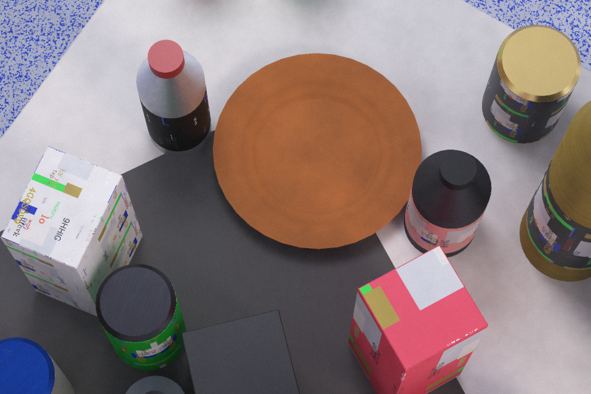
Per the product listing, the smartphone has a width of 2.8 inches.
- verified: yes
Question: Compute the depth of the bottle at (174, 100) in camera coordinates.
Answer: 47.2 inches

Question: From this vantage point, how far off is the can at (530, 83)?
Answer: 48 inches

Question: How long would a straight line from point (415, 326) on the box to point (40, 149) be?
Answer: 17.3 inches

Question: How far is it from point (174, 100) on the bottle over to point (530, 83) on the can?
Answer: 12.2 inches

